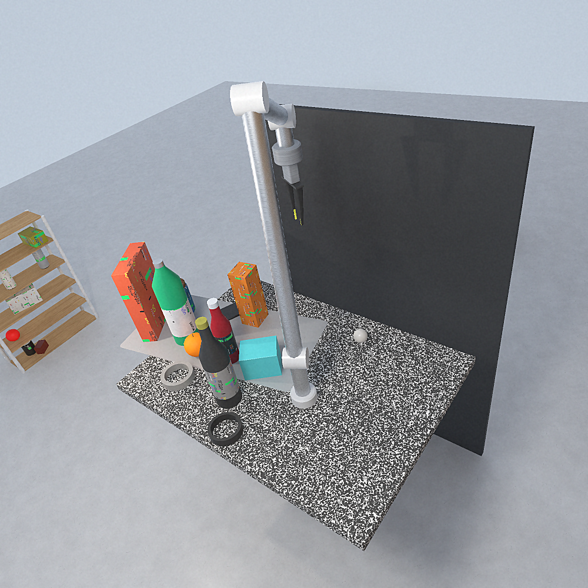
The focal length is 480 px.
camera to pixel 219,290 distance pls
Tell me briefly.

Approximately 10.1 ft.

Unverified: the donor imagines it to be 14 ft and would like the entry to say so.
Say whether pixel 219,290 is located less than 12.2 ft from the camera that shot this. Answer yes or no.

Yes.

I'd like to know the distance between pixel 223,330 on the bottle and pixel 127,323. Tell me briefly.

approx 5.7 ft

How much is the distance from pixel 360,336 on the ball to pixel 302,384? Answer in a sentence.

They're about 0.9 ft apart.

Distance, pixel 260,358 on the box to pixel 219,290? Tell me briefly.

Roughly 5.7 ft.

